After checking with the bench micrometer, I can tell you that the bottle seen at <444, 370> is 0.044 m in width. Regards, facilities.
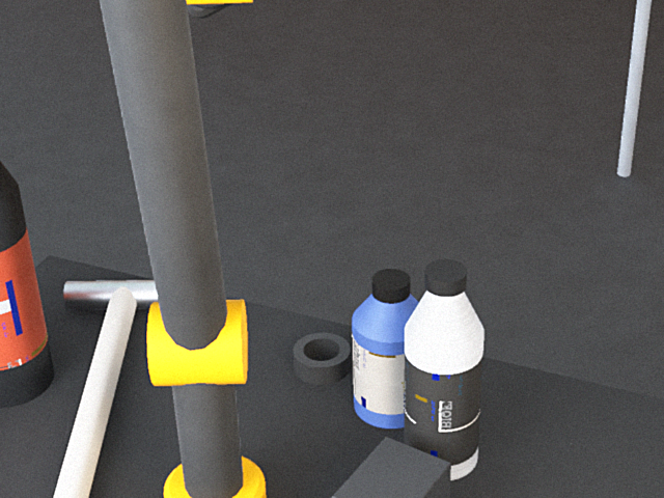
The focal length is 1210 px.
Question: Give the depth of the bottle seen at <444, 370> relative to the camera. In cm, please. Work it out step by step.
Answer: Real size = 4.4 cm (given)
Opposite edges: (405, 369), (482, 370)
Apparent size = sqrt((482 - 405)^2 + (370 - 369)^2) = 77 px
Depth = focal length * real size / apparent size = 1210 * 4.4 / 77 = 69.1 cm
